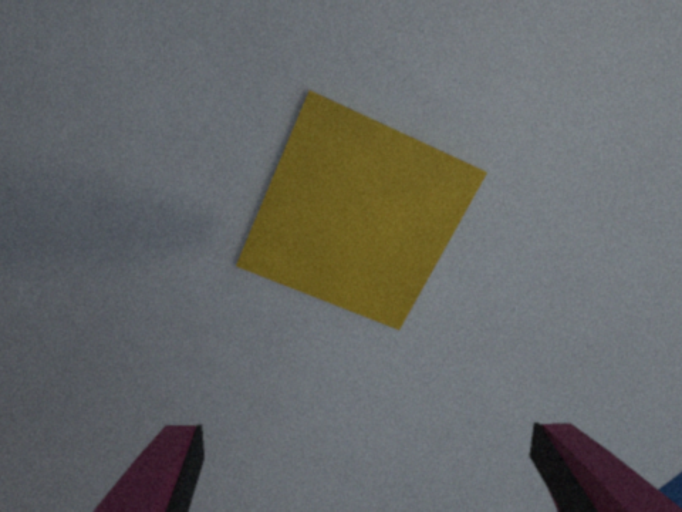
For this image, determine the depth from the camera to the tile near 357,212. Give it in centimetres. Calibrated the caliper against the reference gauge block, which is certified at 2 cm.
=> 25
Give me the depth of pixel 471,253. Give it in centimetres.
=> 26
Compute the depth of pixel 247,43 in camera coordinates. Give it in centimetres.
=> 22
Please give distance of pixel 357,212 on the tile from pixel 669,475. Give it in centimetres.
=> 25
